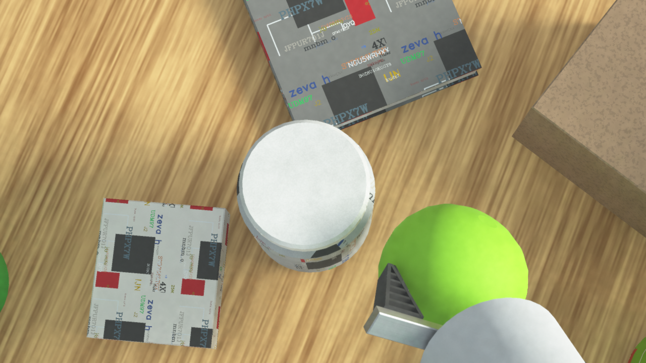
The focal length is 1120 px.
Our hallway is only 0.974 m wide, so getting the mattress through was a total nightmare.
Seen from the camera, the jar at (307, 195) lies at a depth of 0.584 m.
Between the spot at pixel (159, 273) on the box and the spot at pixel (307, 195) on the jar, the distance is 0.125 m.
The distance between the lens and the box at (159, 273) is 0.66 m.
